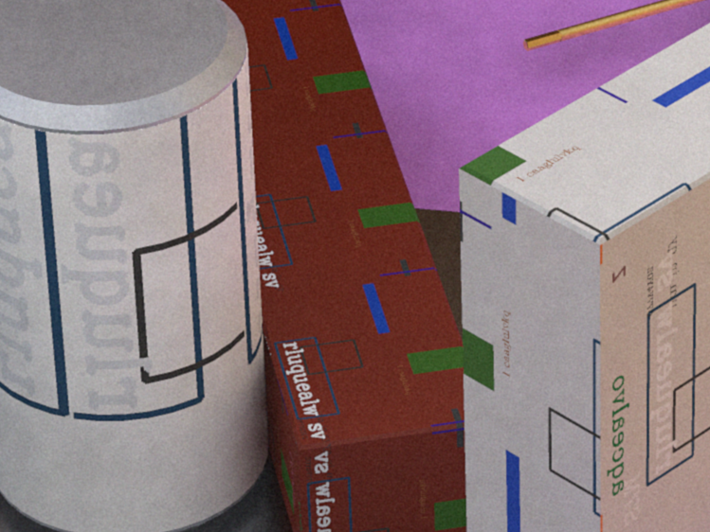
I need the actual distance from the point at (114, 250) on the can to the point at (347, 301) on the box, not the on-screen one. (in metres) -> 0.084
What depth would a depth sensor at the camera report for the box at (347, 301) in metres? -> 1.105
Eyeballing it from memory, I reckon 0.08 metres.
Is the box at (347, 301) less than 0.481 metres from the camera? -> no
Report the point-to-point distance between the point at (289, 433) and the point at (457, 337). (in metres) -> 0.048
